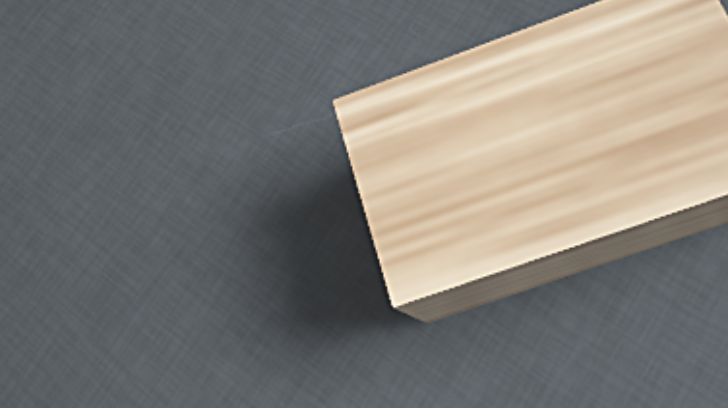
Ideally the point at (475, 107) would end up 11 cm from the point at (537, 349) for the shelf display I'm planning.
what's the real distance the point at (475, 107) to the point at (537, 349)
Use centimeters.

~7.2 cm

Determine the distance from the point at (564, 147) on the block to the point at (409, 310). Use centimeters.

~5.4 cm

